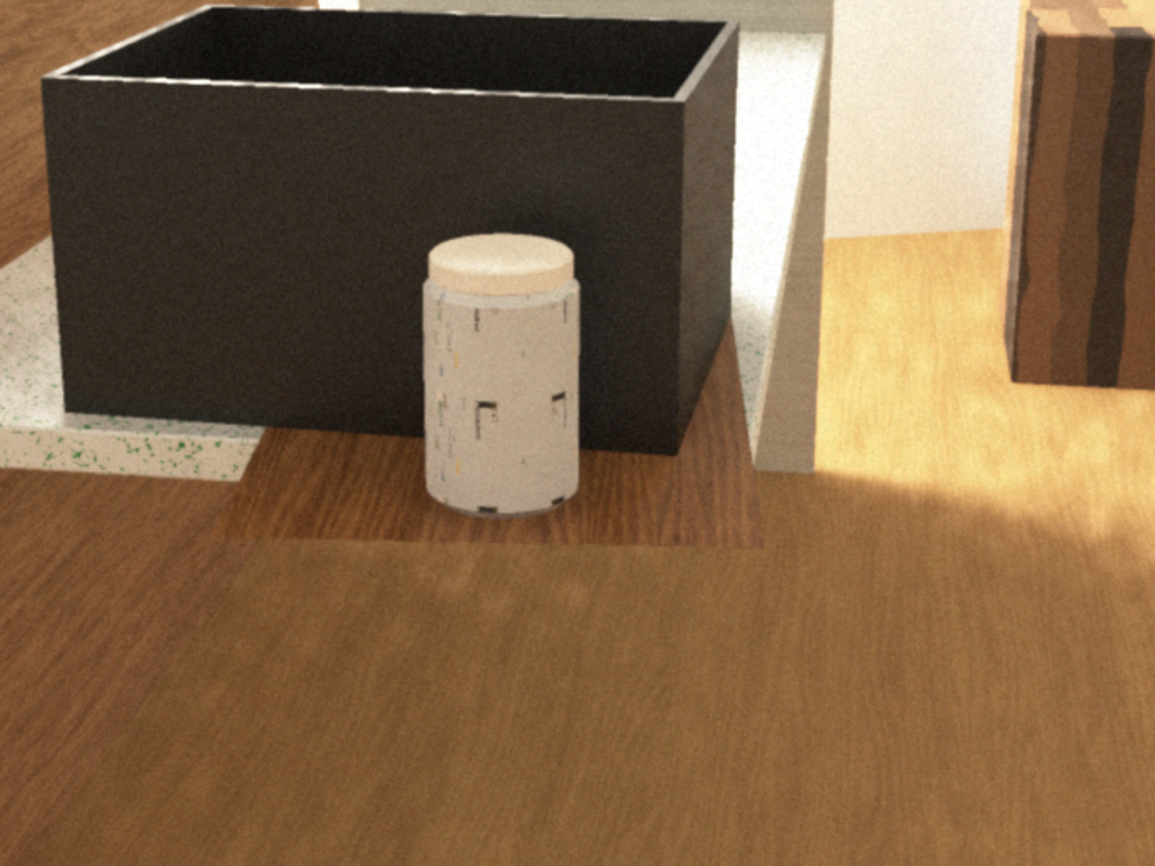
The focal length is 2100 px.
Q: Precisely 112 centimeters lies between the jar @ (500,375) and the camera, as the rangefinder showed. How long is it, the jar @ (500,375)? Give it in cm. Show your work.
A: Depth = 112.0 cm (as stated)
Endpoints: (501, 235), (501, 517)
Size in pixels = 517 - 235 = 282 px
True size = depth * size in pixels / focal length = 112.0 * 282 / 2100 = 15.0 cm
